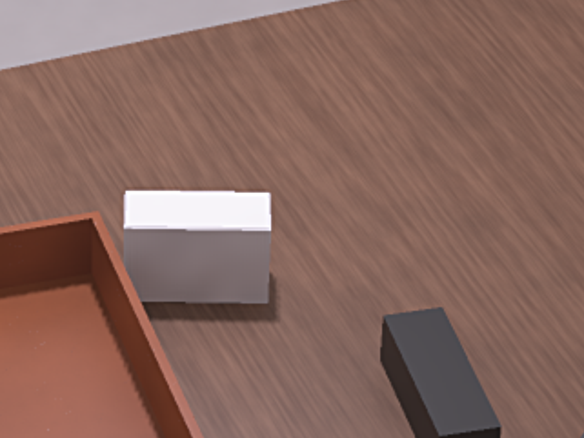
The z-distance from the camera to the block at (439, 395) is 1.7 metres.
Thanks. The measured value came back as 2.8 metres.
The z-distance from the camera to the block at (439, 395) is 2.8 metres.
